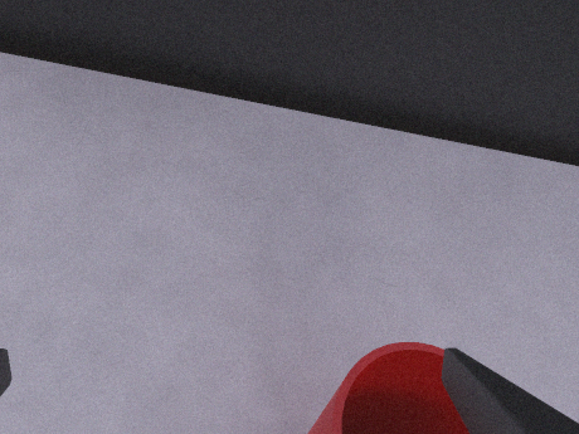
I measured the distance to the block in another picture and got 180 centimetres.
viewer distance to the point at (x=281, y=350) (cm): 27.4
